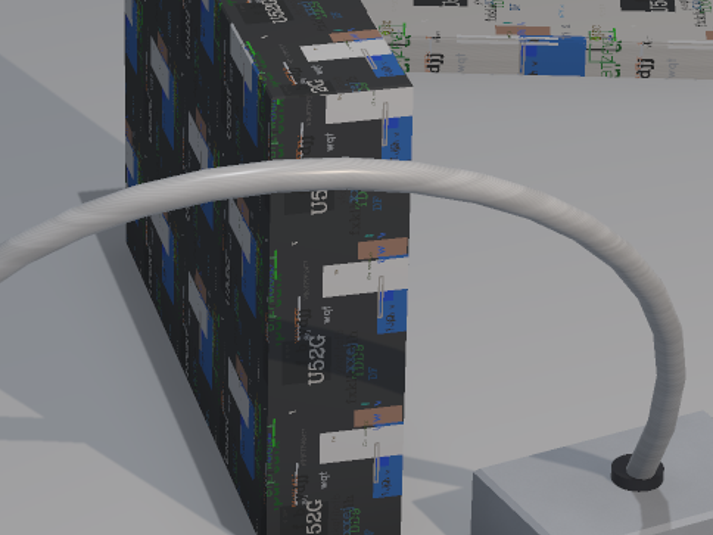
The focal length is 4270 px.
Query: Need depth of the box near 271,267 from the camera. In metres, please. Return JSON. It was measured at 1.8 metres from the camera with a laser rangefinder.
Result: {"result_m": 1.8}
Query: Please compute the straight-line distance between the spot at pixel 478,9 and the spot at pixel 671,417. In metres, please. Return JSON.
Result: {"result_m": 0.6}
